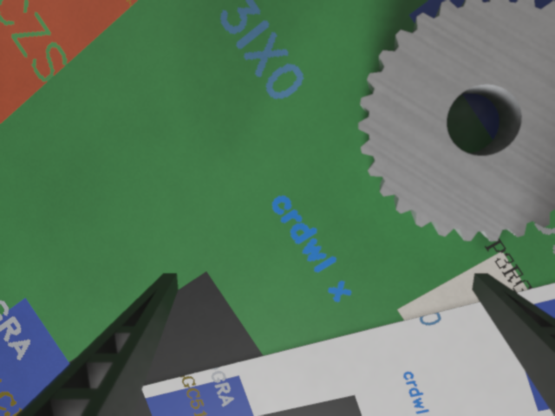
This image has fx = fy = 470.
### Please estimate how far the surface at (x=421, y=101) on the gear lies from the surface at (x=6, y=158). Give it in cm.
12.2 cm

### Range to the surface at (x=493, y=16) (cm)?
9.3 cm

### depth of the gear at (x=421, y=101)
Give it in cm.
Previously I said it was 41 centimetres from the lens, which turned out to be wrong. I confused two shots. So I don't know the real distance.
9.8 cm

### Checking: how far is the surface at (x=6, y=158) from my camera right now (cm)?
14.4 cm

